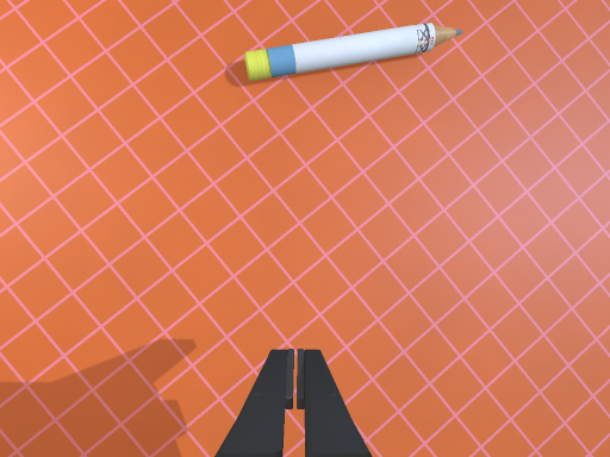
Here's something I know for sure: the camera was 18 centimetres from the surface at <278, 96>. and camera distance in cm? That's given as 18 cm.
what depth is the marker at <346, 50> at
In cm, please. The camera is 17.1 cm from the marker at <346, 50>.
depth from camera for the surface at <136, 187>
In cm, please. 17.2 cm.
